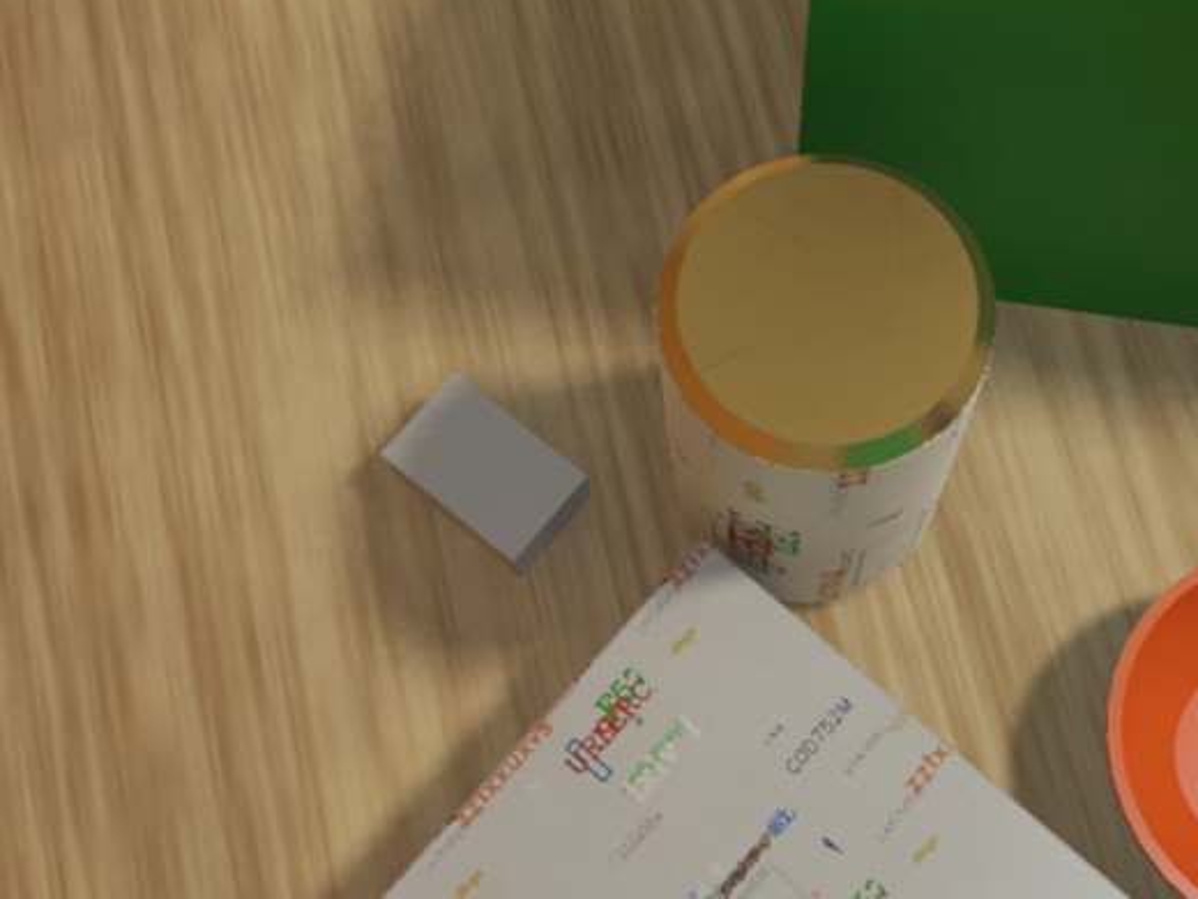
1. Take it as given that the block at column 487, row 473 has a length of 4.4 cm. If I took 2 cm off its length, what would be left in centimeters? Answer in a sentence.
It works out to 2.4 cm.
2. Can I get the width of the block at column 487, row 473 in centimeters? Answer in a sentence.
Edge to edge, the block at column 487, row 473 spans 2.8 cm.
